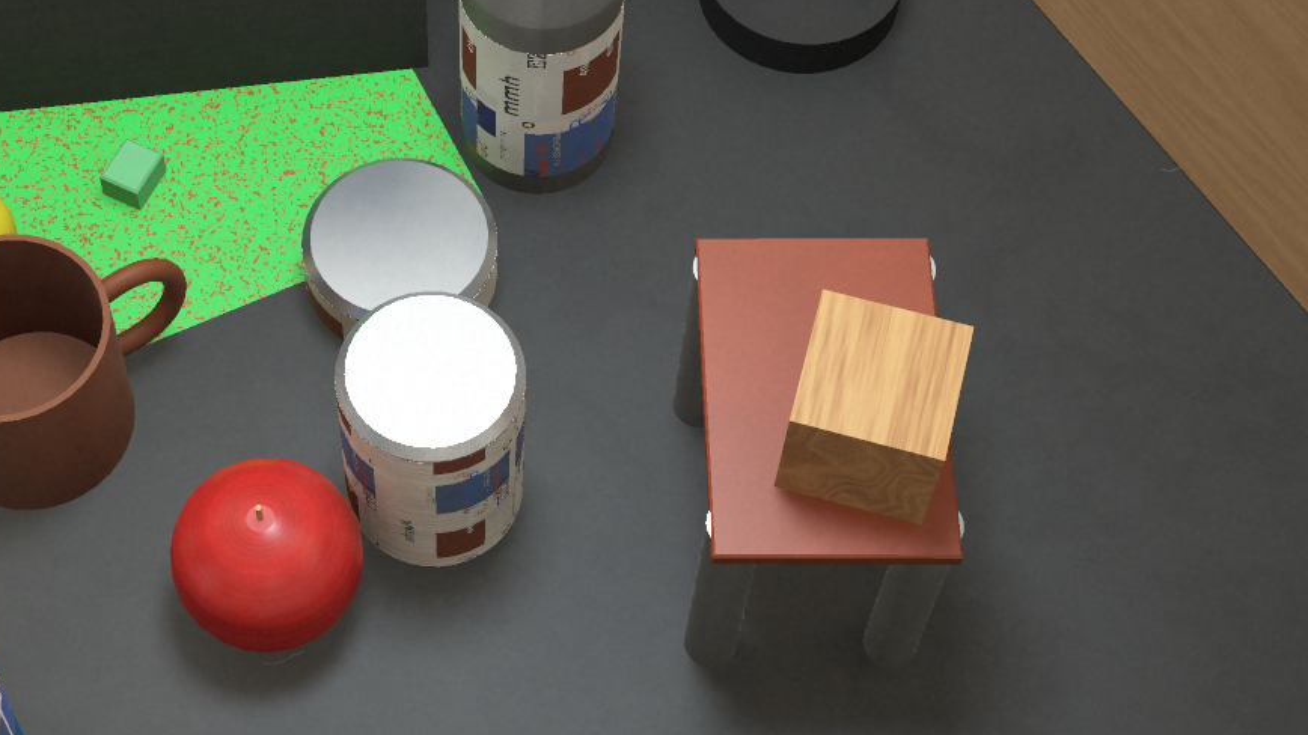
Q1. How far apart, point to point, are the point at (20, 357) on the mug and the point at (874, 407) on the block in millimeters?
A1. 394

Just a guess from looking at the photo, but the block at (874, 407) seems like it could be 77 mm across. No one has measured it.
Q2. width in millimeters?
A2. 54

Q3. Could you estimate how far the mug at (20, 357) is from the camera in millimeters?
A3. 1093

